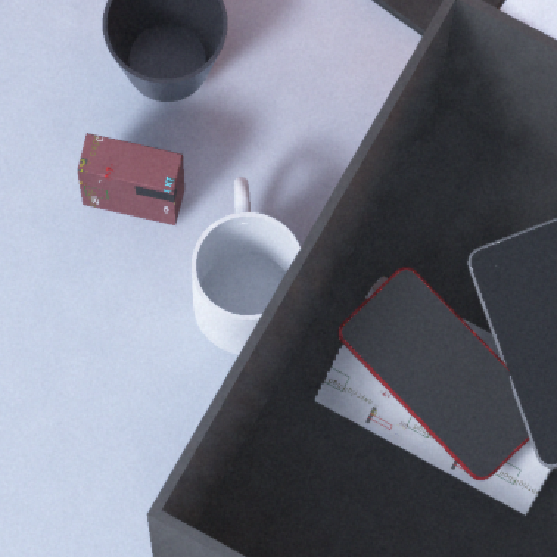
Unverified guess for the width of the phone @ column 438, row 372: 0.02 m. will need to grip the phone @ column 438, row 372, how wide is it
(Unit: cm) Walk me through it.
Distance ≈ 217.7 cm
Endpoints: (407, 408), (479, 339)
Apparent size = √((479 - 407)² + (408 - 339)²) = 100 px
Focal length ≈ 3250 px
Real size = distance × apparent size / focal length = 217.7 × 100 / 3250 = 6.7 cm
